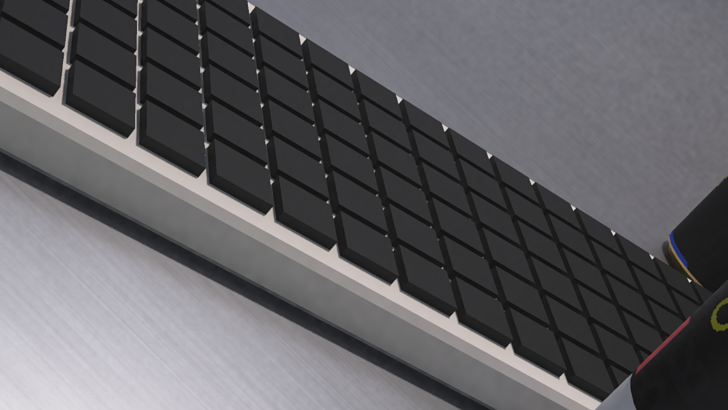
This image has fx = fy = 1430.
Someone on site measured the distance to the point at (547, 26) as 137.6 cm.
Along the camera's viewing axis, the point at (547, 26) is 137.6 cm out.
